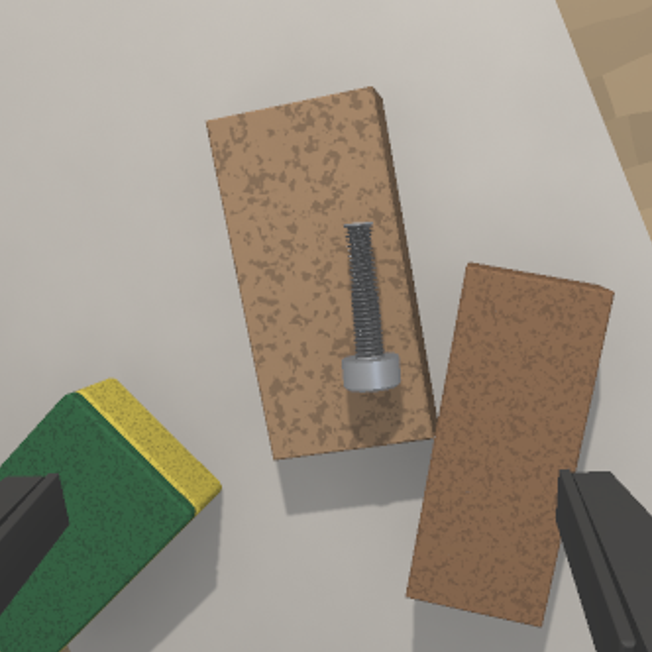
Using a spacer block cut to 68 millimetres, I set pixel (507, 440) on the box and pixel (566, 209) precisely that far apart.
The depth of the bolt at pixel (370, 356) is 184 millimetres.
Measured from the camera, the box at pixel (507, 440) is 181 millimetres away.
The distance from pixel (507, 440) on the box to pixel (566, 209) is 68 millimetres.
